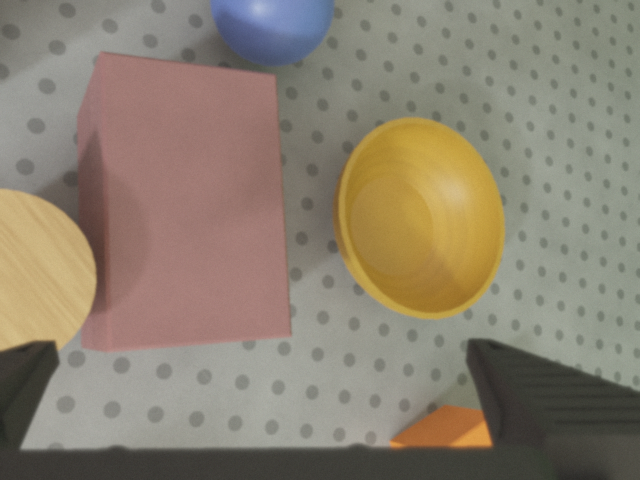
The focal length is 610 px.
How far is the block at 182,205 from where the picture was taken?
around 20.5 centimeters
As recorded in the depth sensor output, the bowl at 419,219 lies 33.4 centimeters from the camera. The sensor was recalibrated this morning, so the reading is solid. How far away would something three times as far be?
100.2 centimeters
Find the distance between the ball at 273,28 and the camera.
around 26.1 centimeters
